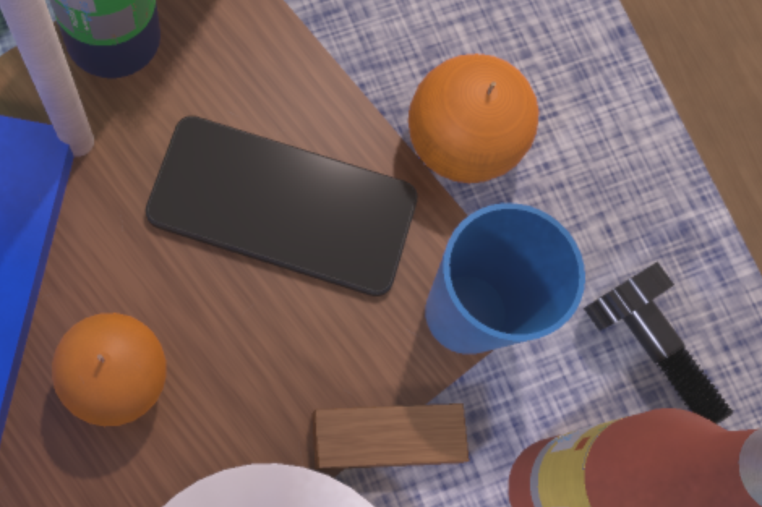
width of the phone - 72 millimetres
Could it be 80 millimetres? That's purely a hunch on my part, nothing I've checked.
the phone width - 72 millimetres
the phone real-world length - 151 millimetres
